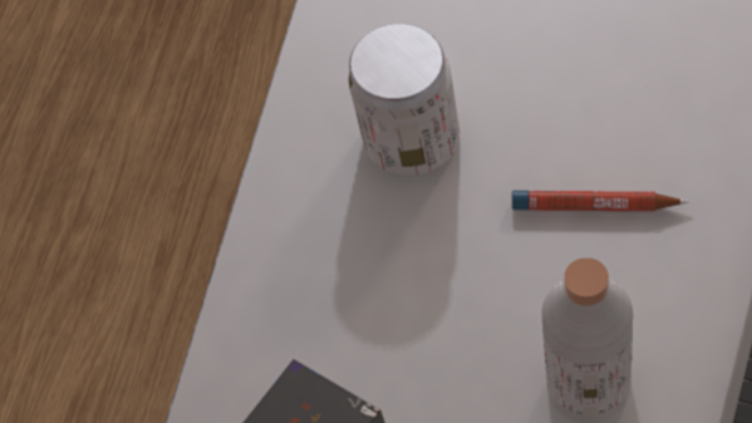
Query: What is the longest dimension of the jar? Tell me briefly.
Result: close to 4.7 inches
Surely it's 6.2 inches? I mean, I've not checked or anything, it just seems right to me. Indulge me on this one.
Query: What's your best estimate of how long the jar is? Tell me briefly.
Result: Around 4.7 inches long.
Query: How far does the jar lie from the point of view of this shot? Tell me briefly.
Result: The camera is 45.5 inches from the jar.
